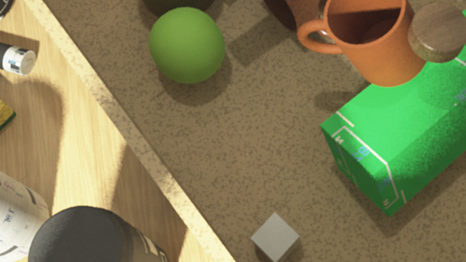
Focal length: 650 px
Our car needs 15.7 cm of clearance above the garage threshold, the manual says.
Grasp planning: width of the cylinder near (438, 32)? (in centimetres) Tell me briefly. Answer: 4.3 cm, roughly.
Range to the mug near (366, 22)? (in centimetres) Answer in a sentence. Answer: The depth is 59 cm.
